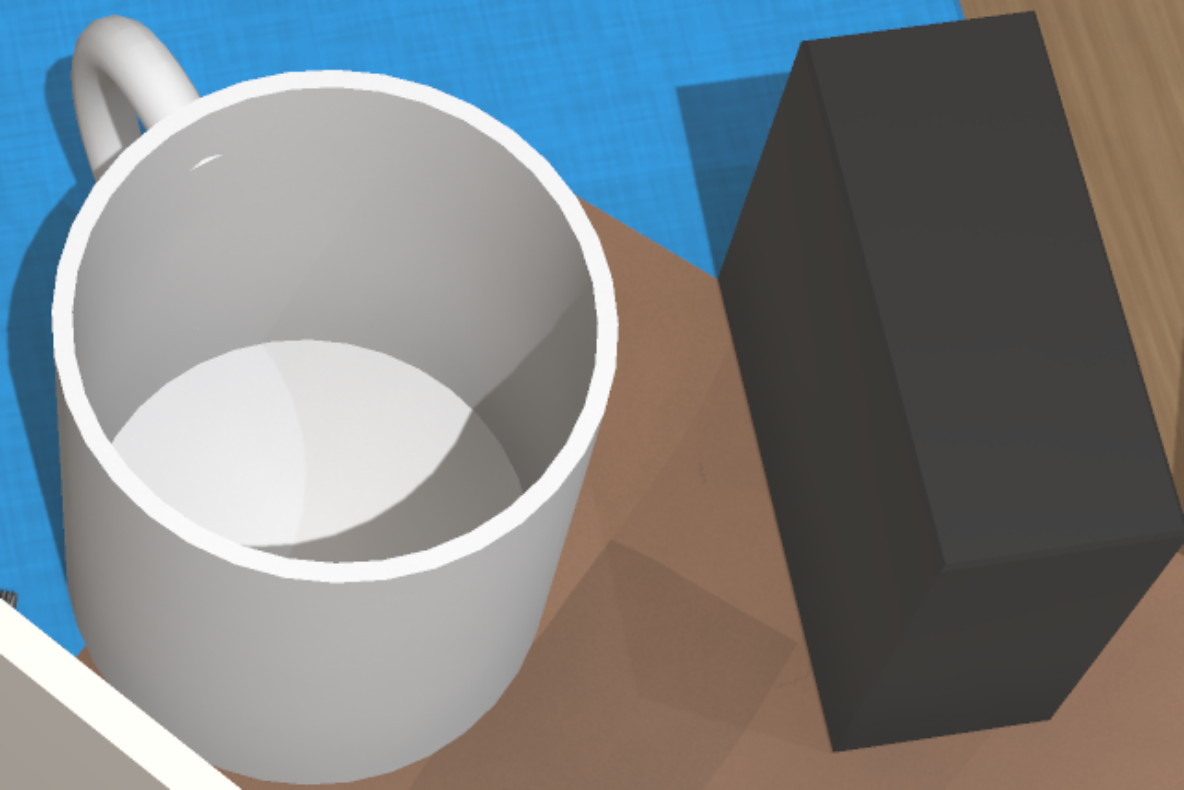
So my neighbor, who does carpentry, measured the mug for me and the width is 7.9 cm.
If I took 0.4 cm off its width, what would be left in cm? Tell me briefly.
That would be 7.5 cm.
